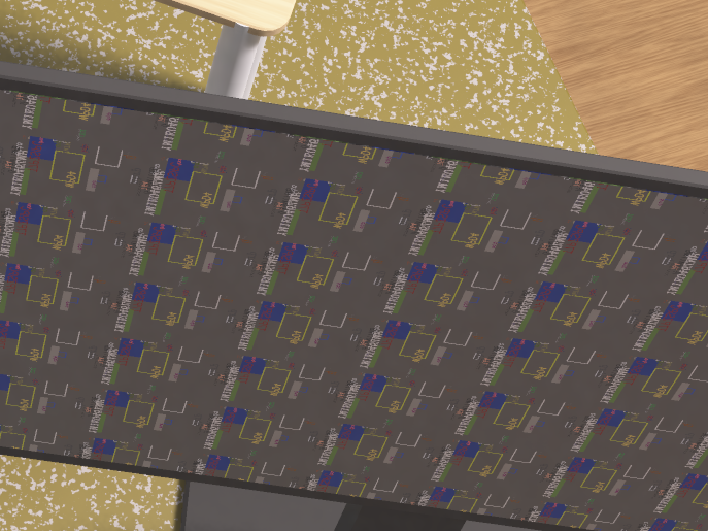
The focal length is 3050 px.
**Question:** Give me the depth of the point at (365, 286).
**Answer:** 4.4 ft.

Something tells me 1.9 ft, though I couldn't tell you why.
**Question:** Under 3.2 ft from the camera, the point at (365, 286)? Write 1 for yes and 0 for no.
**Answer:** 0

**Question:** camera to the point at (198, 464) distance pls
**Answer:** 5 ft.

